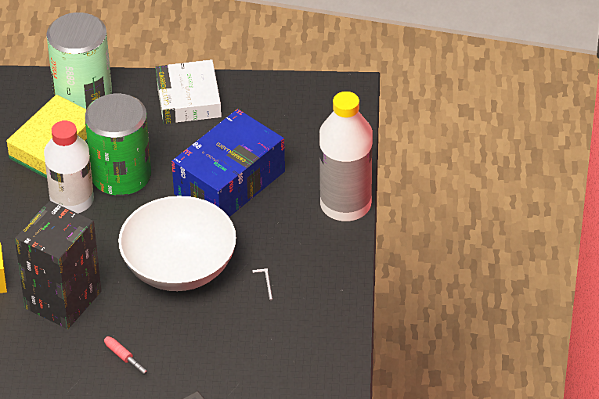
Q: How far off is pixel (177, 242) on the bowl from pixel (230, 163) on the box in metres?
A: About 0.12 metres.
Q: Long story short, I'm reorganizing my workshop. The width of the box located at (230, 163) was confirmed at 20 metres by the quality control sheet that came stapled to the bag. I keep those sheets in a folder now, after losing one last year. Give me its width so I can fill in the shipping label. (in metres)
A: That 20 metres doesn't fit this picture. I'd estimate 0.13 metres.
